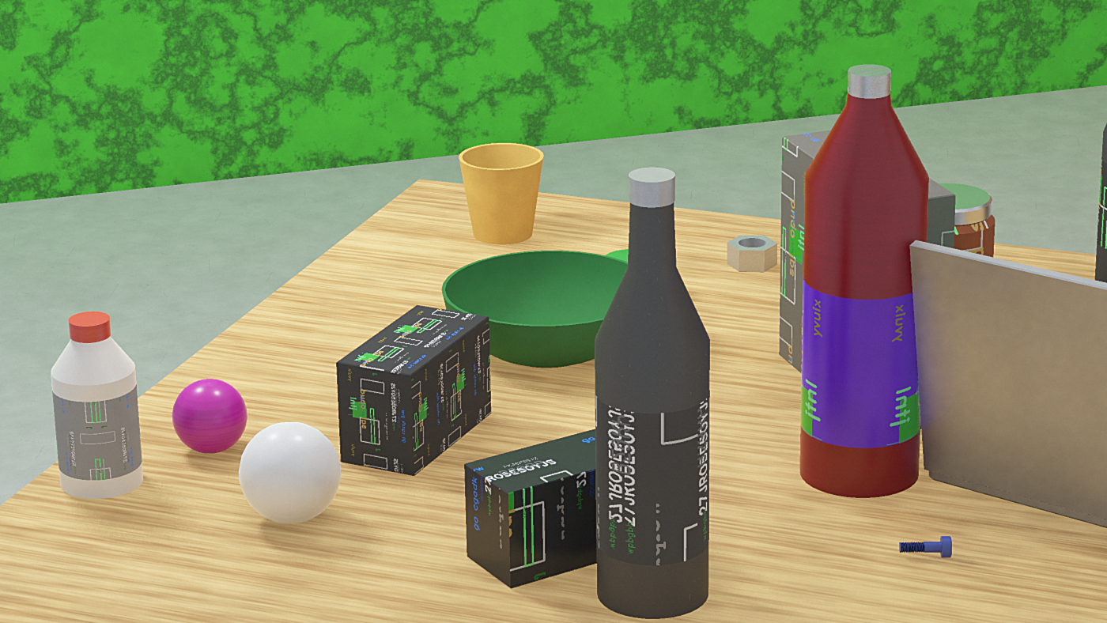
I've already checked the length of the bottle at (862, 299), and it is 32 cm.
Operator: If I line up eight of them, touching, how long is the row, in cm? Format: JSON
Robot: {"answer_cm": 256}
